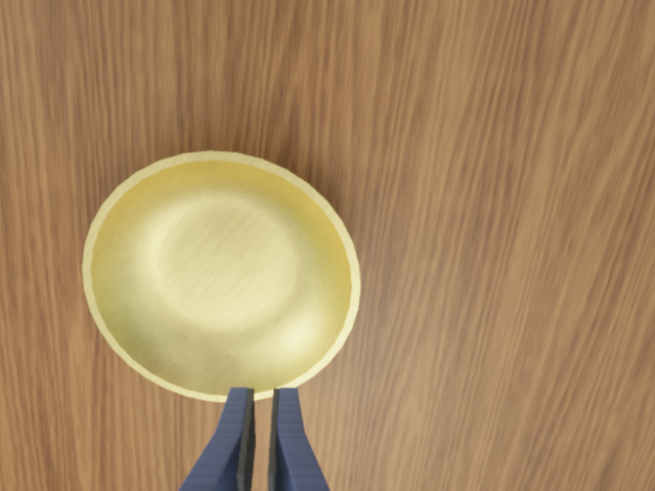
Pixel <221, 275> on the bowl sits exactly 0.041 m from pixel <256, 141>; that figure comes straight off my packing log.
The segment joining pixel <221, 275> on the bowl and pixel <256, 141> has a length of 0.041 m.
